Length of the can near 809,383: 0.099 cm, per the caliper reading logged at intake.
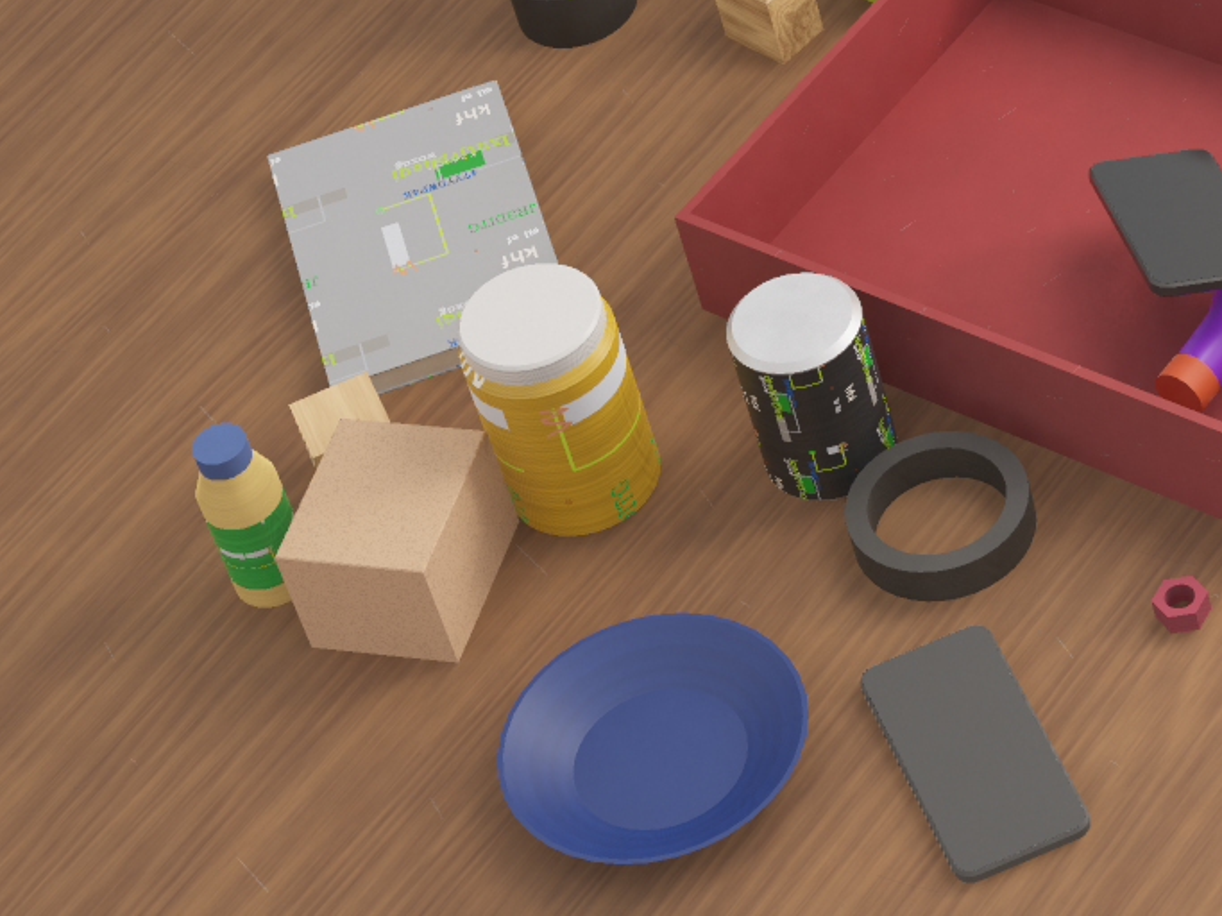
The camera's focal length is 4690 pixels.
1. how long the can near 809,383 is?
About 13 cm, going by the photo. Is 0.099 cm a typo?
